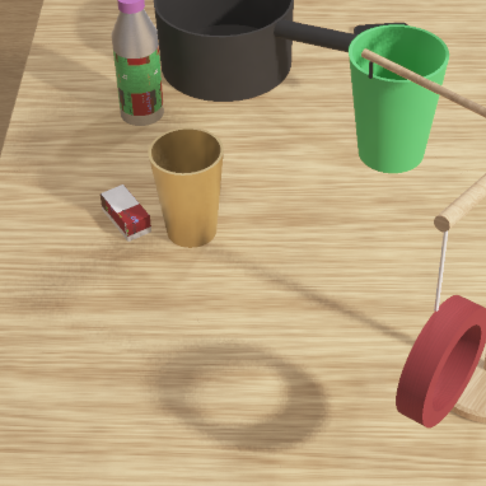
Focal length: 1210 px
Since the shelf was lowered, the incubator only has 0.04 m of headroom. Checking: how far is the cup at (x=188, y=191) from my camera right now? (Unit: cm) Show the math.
True span ≈ 12.6 cm
Opposite edges: (186, 127), (186, 247)
Span in the image = 247 - 127 = 120 px
Depth = focal length · true span / span in the image = 1210 · 12.6 / 120 = 127.0 cm
